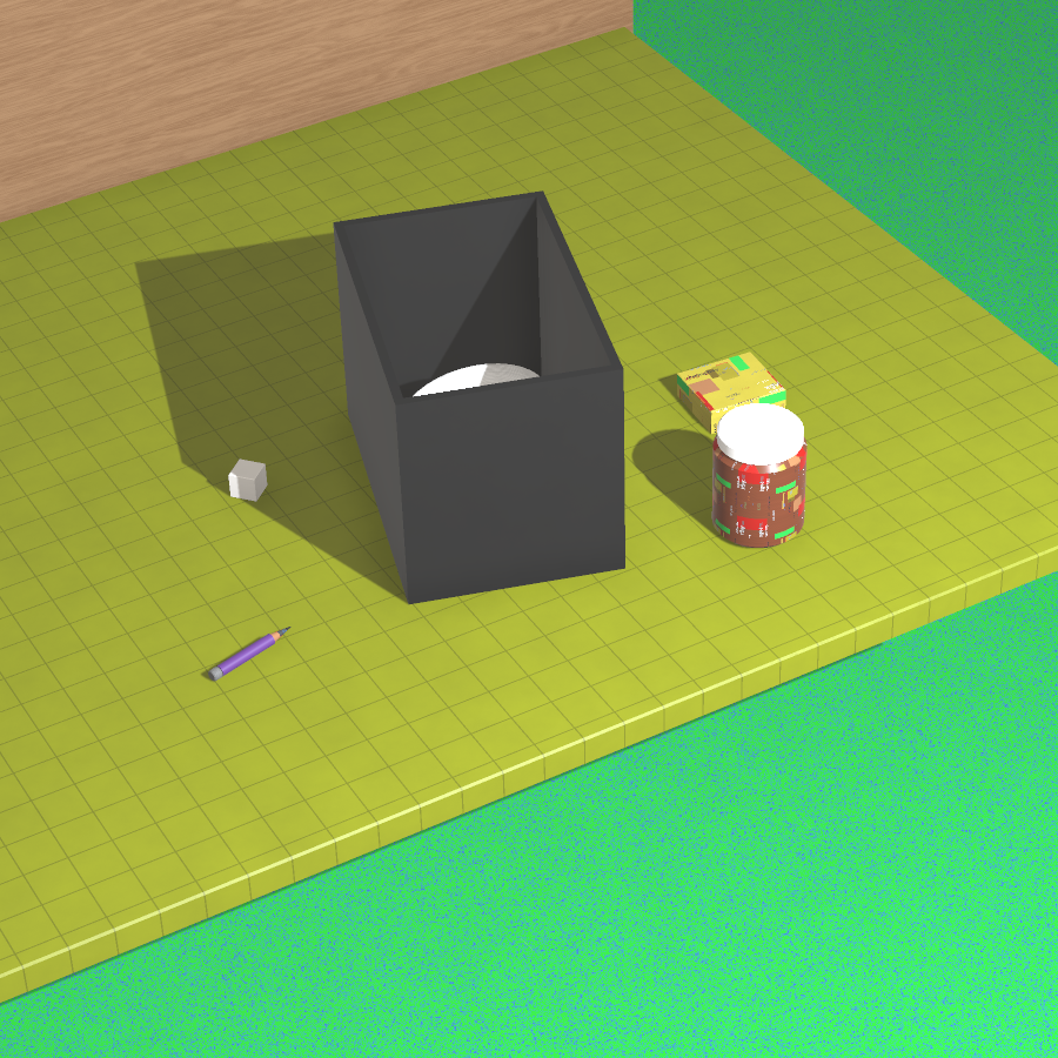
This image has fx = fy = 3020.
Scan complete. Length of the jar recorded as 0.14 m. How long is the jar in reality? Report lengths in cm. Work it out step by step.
Actual size = 14.0 cm (as stated)
There's nothing to calculate: the length is 14.0 cm.
